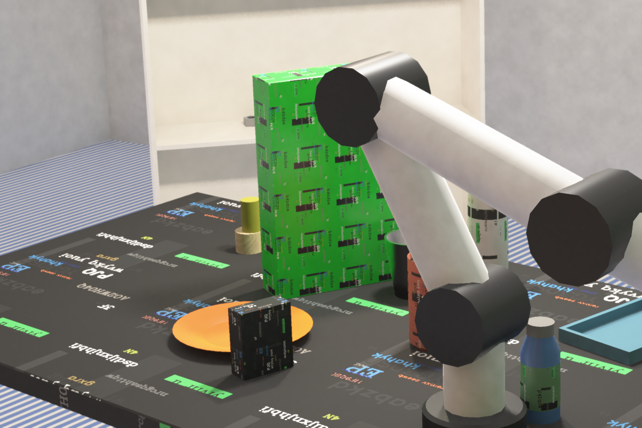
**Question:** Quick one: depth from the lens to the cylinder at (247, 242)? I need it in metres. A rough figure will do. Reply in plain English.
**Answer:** The range from the camera to the cylinder at (247, 242) is 2.3 m.

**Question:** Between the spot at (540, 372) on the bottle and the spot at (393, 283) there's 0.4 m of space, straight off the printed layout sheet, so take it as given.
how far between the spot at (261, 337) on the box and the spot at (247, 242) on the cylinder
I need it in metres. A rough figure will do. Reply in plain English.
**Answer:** Measured in 3D, the distance from the spot at (261, 337) on the box to the spot at (247, 242) on the cylinder is 0.4 m.

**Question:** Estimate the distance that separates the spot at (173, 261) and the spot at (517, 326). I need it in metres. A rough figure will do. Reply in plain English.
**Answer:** The segment joining the spot at (173, 261) and the spot at (517, 326) has a length of 0.7 m.

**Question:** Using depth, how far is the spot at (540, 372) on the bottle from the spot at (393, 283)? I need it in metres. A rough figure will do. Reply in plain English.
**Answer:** The Euclidean distance from the spot at (540, 372) on the bottle to the spot at (393, 283) measures 0.4 m.

